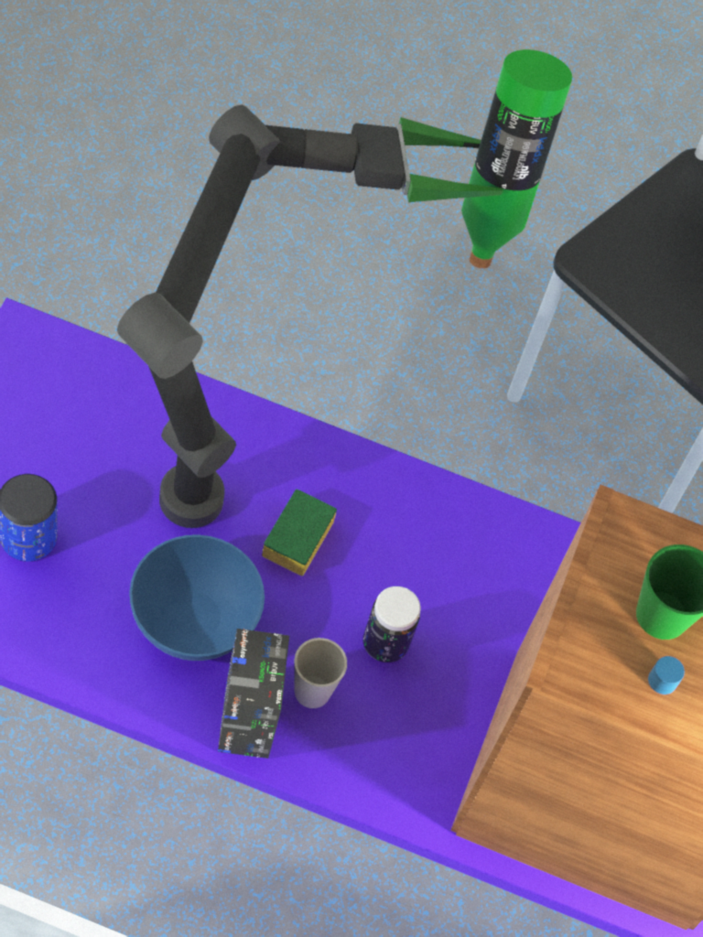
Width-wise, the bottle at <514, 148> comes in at 0.09 m.
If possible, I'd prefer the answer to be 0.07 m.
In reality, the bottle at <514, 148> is 0.09 m wide.
